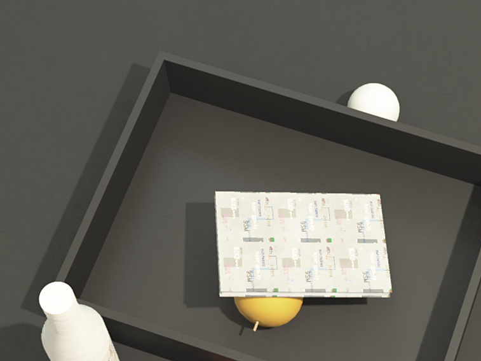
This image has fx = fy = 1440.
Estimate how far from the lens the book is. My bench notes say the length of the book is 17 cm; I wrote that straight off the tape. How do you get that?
True span ≈ 17.0 cm (from the question)
Endpoints: (217, 244), (385, 244)
Span in the image = 385 − 217 = 168 px
Depth = focal length × true span ÷ span in the image = 1440 × 17.0 ÷ 168 = 145.7 cm
